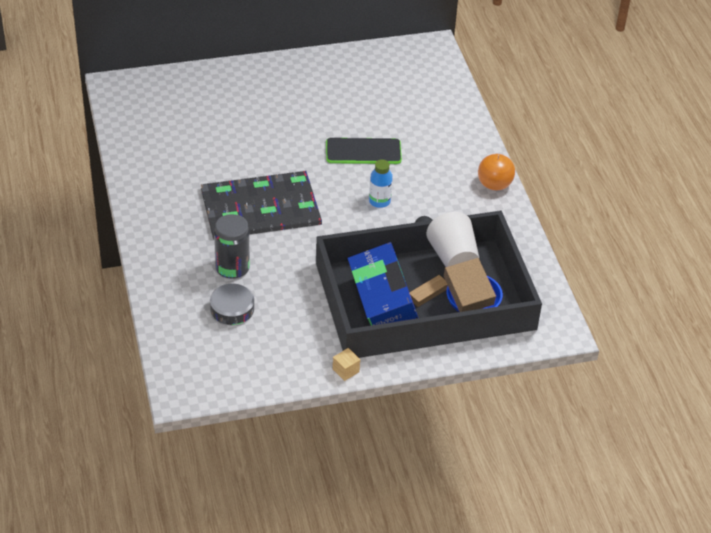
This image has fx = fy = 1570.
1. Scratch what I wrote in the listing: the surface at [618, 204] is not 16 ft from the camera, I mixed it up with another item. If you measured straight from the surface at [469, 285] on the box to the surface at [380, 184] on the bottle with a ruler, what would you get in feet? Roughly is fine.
about 1 ft
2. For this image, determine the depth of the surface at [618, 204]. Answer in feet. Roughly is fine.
about 14 ft
